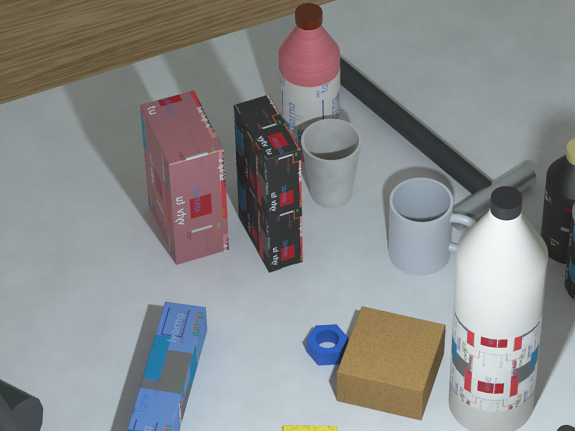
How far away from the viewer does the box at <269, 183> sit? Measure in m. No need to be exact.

About 2.5 meters

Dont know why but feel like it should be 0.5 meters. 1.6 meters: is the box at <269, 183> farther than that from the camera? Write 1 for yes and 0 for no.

1

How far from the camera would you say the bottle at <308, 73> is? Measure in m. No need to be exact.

About 2.6 meters

